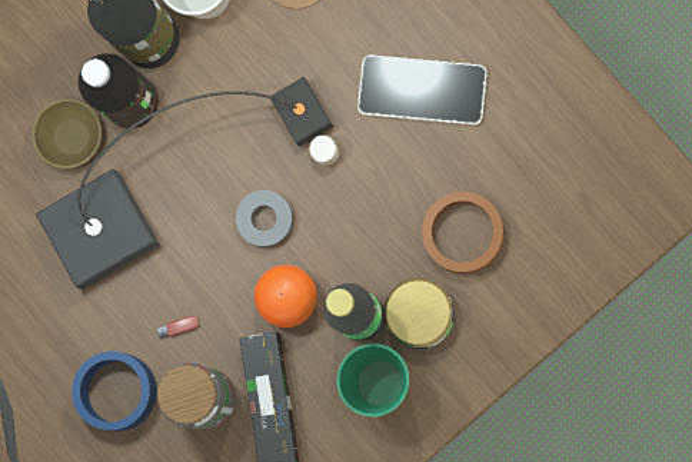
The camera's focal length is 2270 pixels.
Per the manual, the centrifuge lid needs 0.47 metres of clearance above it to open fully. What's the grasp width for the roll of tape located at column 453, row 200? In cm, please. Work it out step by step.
Depth ≈ 278.1 cm
Endpoints: (422, 232), (502, 232)
Apparent span = 502 − 422 = 80 px
Real span = depth × apparent span ÷ focal length = 278.1 × 80 ÷ 2270 = 9.8 cm
